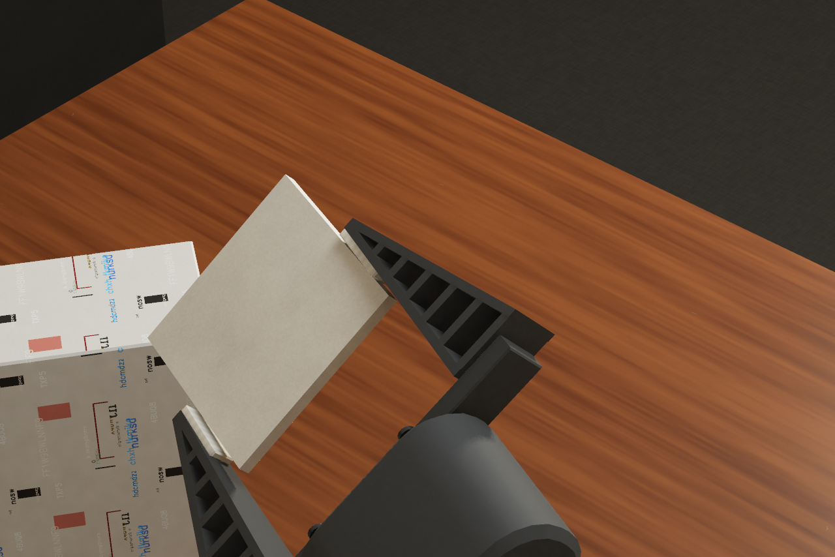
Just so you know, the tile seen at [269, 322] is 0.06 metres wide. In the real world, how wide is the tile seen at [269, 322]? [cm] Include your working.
True size ≈ 6.0 cm (given)
Answer: 6.0 cm
